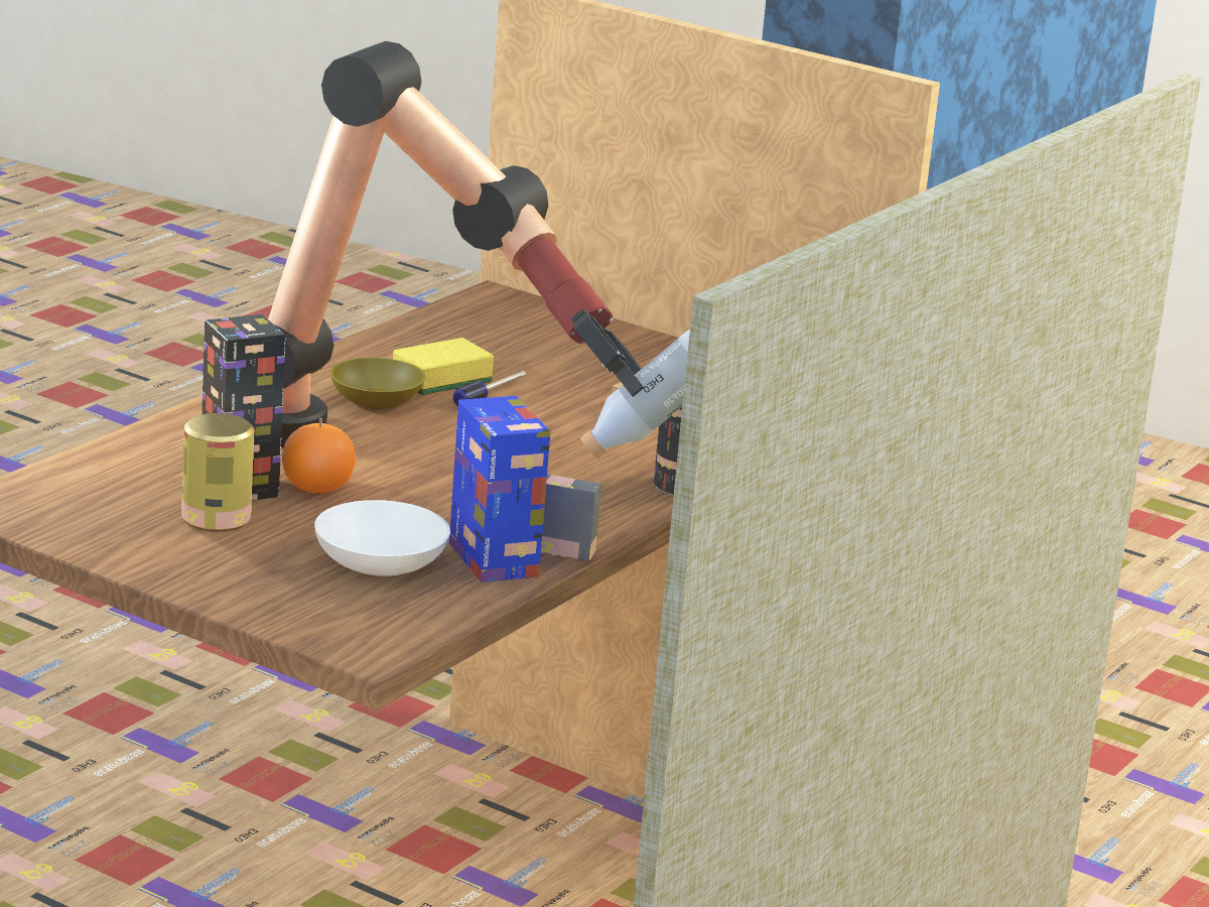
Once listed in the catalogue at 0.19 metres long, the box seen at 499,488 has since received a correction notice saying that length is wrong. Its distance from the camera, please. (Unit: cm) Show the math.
Physical size ≈ 19.4 cm
Edges: (493, 580), (505, 396)
Size in pixels = √((505 - 493)² + (580 - 396)²) = 184 px
Focal length ≈ 2960 px
Distance from the camera = focal length · physical size / size in pixels = 2960 · 19.4 / 184 = 312.1 cm
